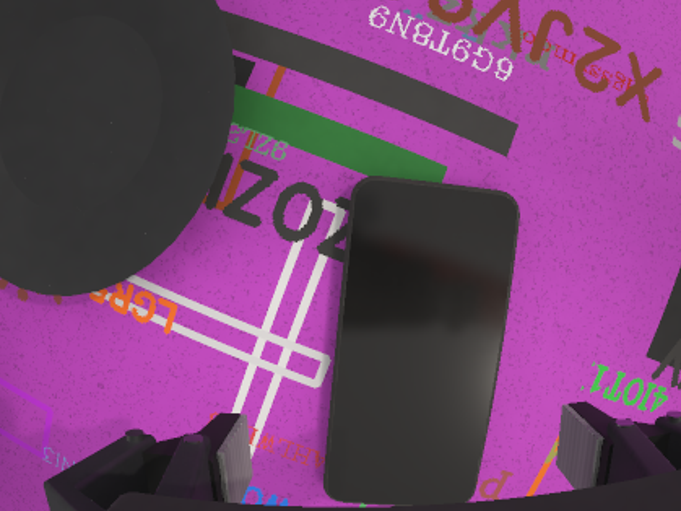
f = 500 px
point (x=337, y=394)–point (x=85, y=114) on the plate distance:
168 millimetres
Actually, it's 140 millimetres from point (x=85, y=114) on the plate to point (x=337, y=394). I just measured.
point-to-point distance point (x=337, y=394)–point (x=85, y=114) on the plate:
140 millimetres
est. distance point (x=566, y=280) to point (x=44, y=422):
223 millimetres
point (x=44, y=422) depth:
184 millimetres
